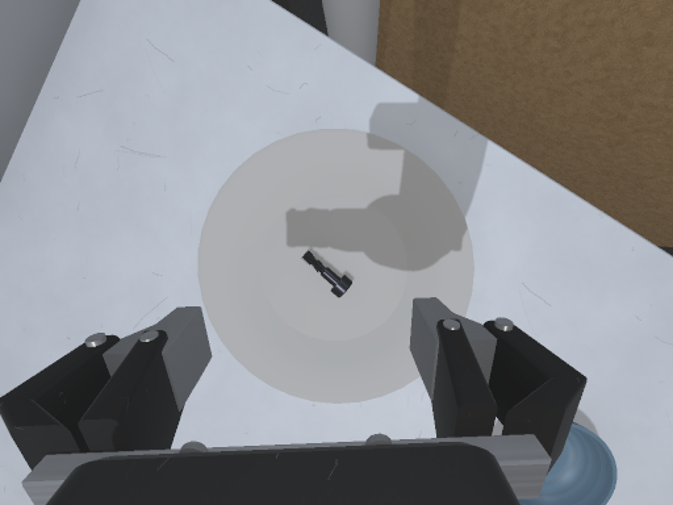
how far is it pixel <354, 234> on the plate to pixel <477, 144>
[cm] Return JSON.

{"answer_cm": 13}

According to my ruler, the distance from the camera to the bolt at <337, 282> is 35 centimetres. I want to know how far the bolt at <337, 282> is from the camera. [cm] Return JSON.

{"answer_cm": 35}

